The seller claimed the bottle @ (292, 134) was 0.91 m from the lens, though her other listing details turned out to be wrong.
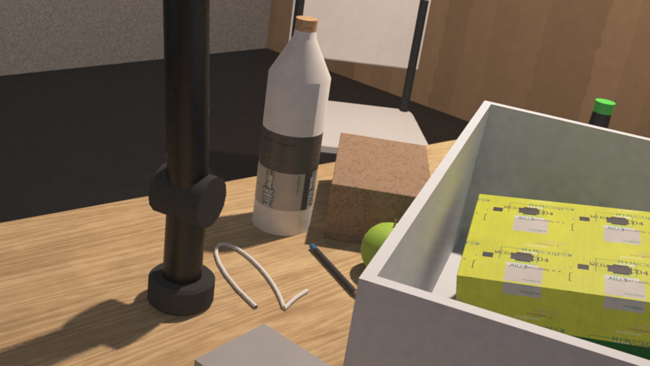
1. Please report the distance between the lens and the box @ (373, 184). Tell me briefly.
It's 1.067 m away.
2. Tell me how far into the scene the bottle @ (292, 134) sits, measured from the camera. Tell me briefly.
Close to 1.012 m.
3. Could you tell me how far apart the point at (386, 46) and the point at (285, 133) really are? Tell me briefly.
Around 1.366 m, point to point.
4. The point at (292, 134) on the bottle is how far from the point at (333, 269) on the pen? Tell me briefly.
approx 0.194 m
